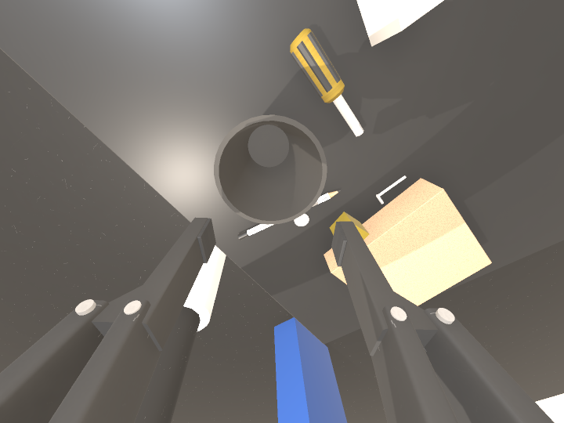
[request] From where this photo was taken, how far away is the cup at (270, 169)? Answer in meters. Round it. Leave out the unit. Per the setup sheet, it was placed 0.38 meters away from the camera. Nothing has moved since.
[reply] 0.38
